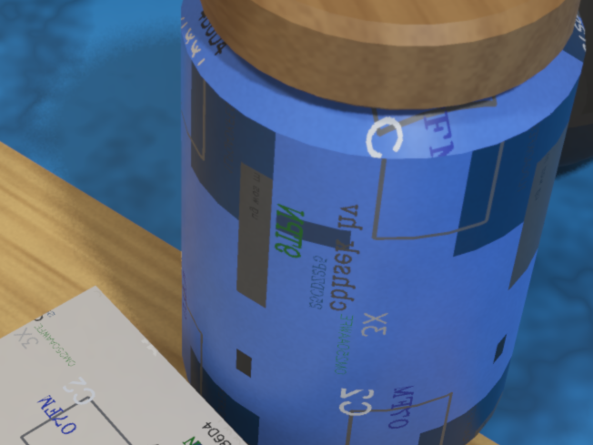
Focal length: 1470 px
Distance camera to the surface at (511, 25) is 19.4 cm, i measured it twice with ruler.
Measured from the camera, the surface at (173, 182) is 31.6 cm away.
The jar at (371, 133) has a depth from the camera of 20.2 cm.
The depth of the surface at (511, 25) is 19.4 cm.
